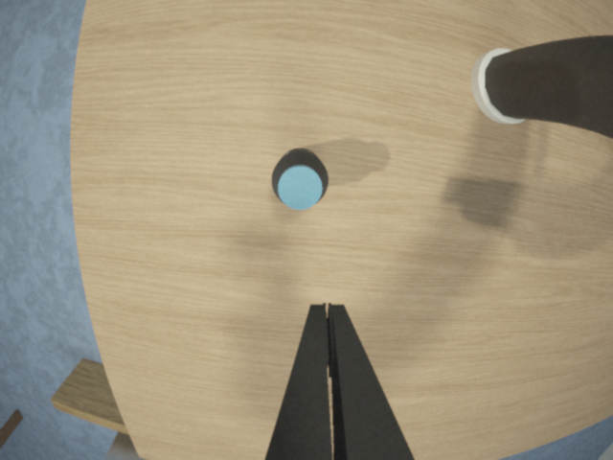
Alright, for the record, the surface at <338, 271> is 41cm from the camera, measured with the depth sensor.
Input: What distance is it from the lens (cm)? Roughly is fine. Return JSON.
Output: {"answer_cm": 41}
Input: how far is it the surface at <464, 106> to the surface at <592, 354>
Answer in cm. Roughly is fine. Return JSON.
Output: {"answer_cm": 68}
